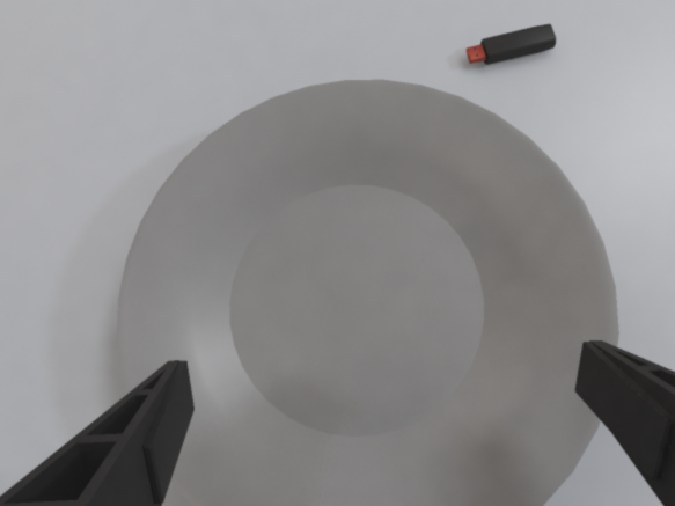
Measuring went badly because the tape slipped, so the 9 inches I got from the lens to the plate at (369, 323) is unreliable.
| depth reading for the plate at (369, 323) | 7.4 inches |
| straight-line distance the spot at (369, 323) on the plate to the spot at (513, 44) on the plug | 5.5 inches |
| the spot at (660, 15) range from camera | 8.6 inches |
